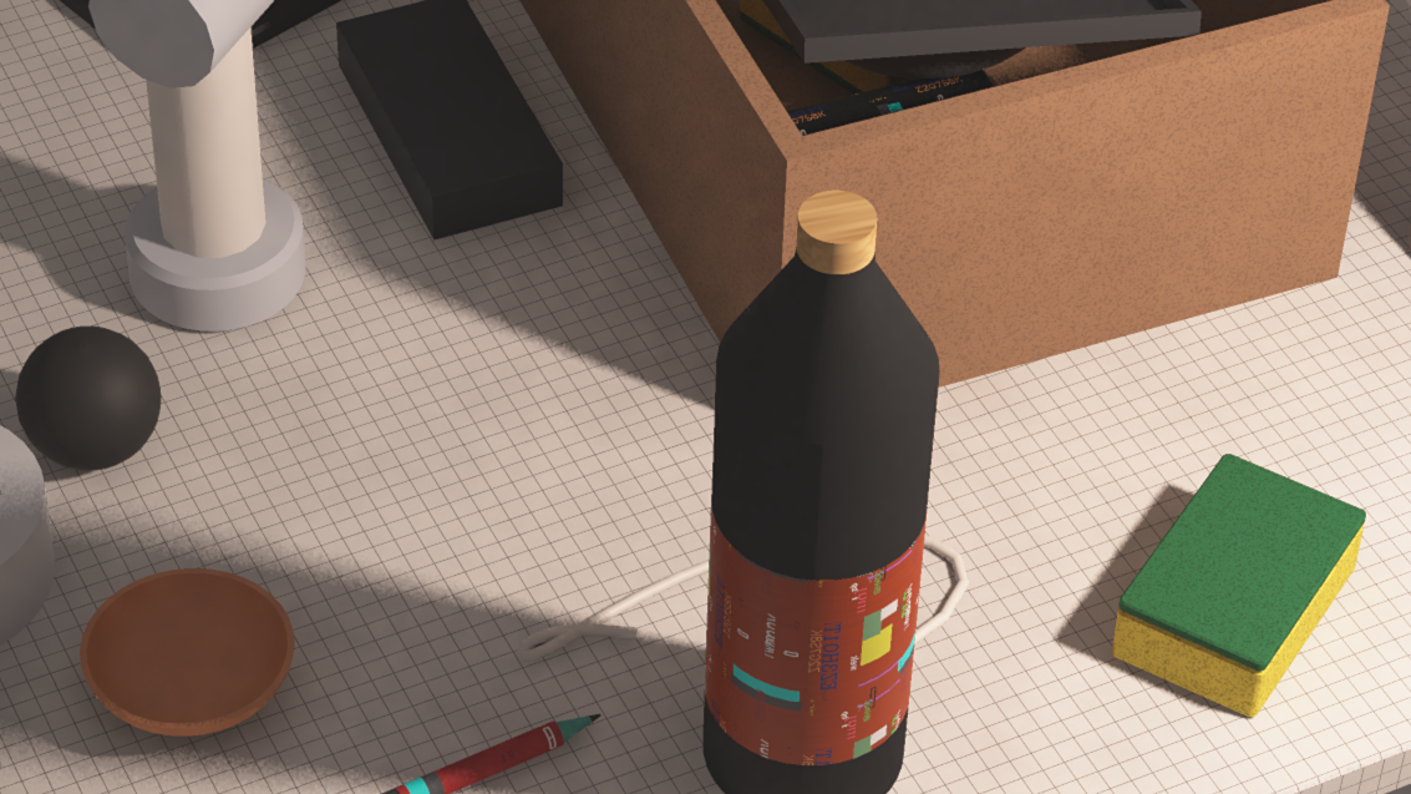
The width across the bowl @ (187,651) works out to 0.3 ft.
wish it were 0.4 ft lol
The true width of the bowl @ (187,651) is 0.3 ft.
